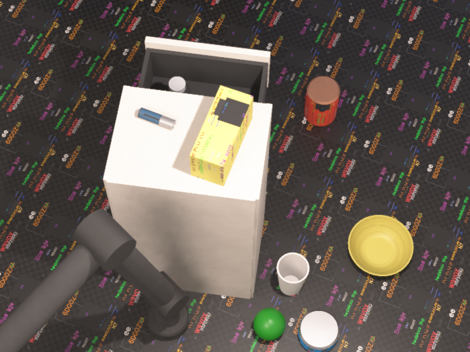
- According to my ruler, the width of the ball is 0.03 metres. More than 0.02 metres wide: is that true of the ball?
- Yes
